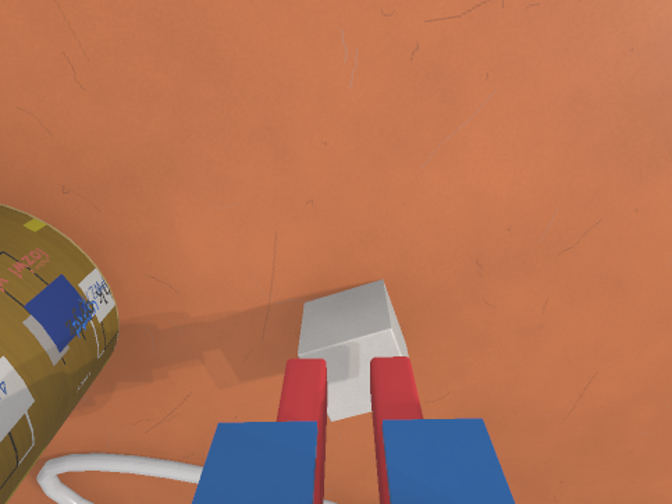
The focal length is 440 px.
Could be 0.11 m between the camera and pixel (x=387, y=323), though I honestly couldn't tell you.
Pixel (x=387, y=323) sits 0.12 m from the camera.
